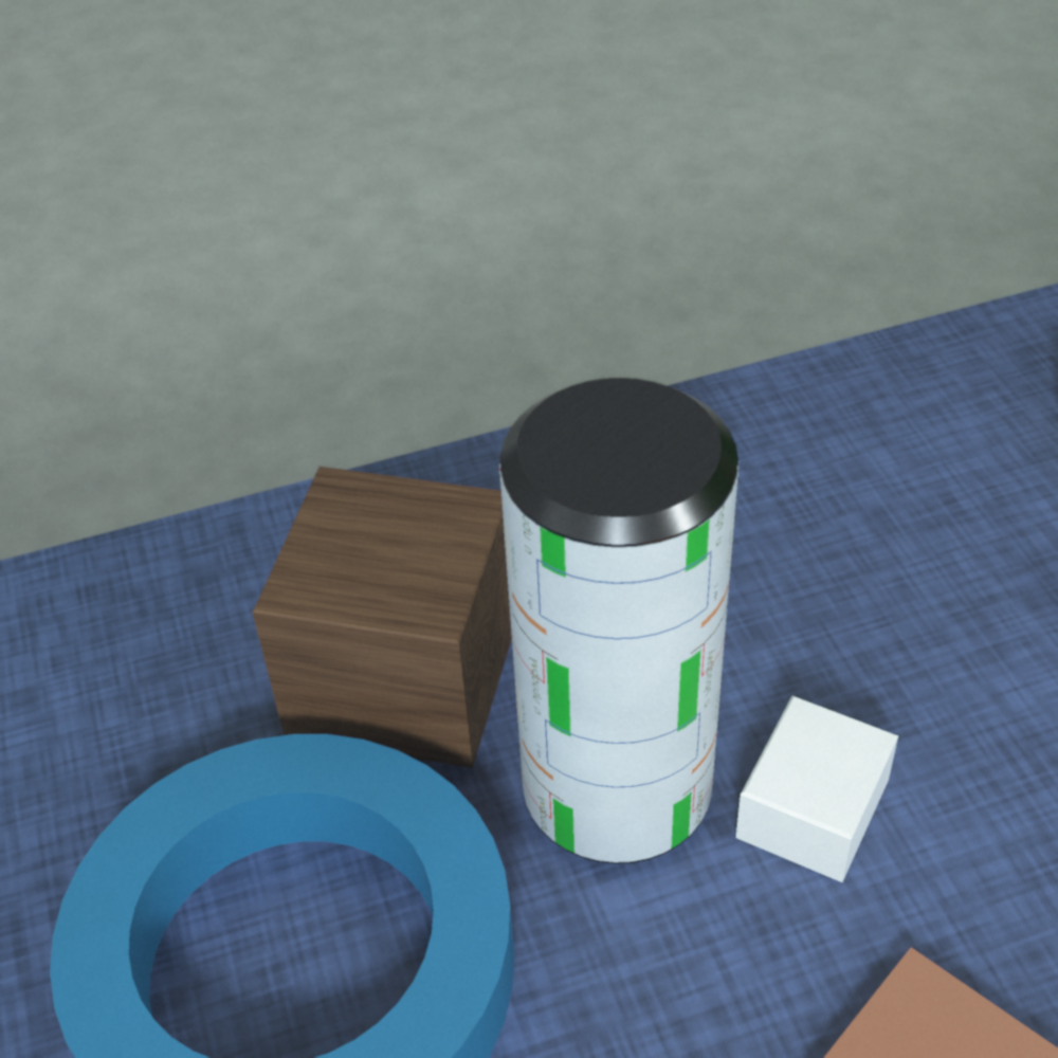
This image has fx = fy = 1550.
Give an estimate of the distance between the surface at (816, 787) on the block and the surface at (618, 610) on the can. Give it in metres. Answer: 0.102 m.
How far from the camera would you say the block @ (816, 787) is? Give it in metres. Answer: 0.41 m.
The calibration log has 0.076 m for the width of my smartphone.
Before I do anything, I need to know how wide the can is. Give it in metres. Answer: 0.05 m.
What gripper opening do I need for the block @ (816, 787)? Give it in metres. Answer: 0.033 m.
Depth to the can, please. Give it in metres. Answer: 0.342 m.
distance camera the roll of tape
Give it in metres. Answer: 0.419 m.
